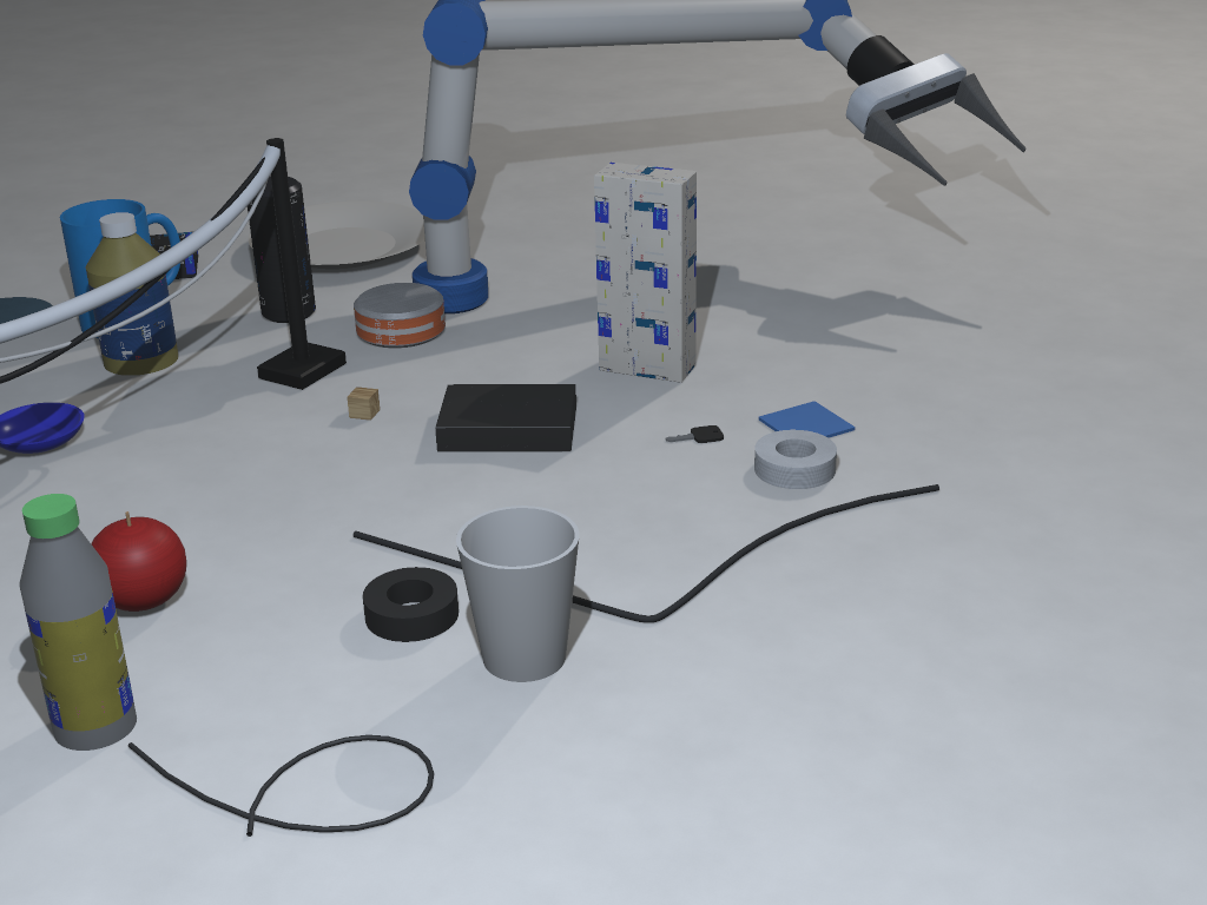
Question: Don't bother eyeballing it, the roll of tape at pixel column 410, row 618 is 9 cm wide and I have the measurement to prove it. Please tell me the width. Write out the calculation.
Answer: Physical size ≈ 9.0 cm (from the question)
So the width is 9.0 cm.
